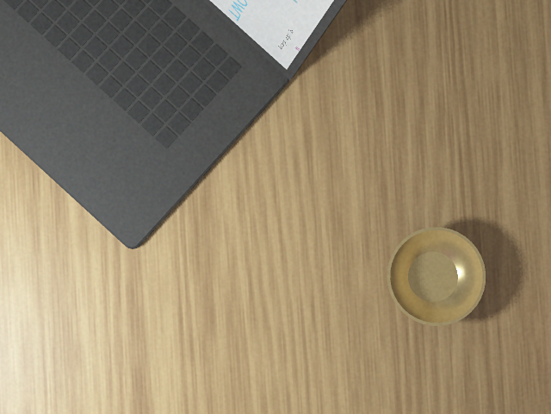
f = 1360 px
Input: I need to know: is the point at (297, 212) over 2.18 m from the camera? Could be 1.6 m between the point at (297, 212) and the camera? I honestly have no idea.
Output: Nope.
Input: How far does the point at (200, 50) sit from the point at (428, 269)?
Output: 0.32 m.
